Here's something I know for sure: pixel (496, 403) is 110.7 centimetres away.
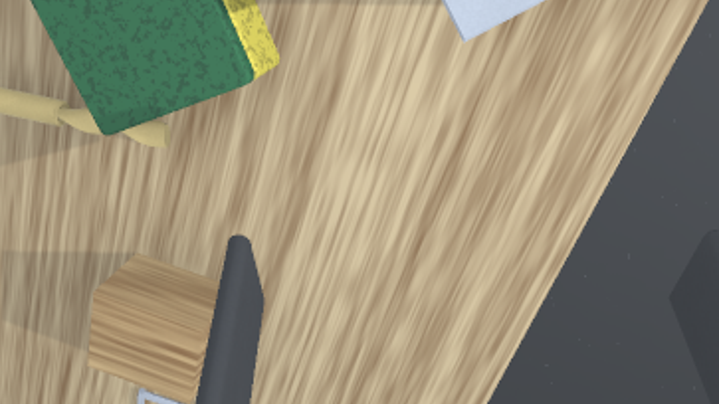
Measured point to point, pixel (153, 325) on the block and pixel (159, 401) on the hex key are 7.9 centimetres apart.
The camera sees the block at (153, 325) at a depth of 25.9 centimetres.
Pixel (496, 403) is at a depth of 110.7 centimetres.
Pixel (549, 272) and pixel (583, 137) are 5.7 centimetres apart.
